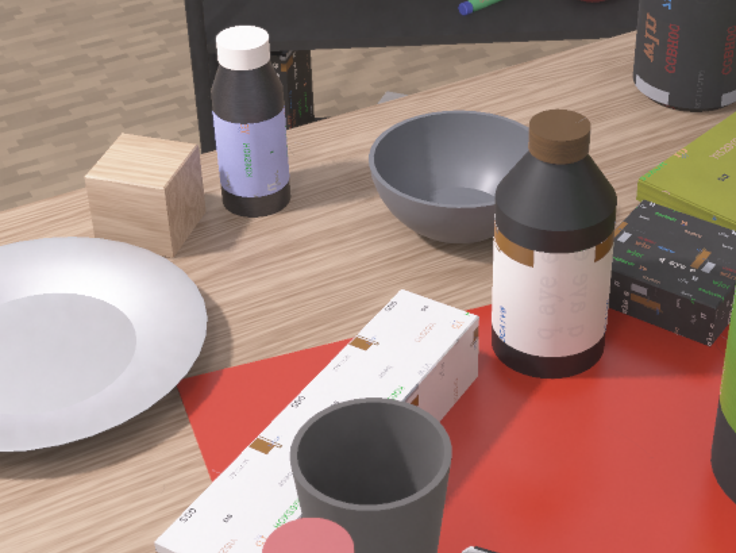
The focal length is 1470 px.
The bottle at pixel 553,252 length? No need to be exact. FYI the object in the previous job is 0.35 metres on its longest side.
My estimate is 0.14 metres.
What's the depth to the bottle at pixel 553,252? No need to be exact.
It's roughly 0.72 metres from the lens.
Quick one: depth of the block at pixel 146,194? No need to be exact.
It's 0.83 metres away.
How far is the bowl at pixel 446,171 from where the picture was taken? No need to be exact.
Somewhere near 0.91 metres.
